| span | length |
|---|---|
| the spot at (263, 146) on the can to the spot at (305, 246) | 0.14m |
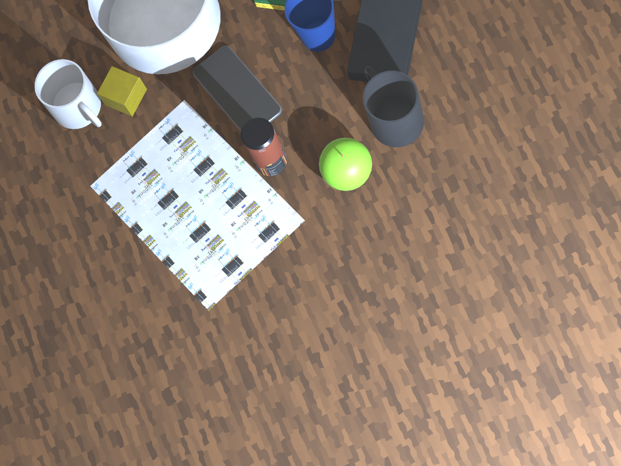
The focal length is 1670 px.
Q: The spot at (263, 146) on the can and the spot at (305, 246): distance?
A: 0.14m
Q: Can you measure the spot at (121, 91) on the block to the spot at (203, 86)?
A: Roughly 0.1m
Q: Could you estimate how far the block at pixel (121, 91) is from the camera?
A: Roughly 2.05m
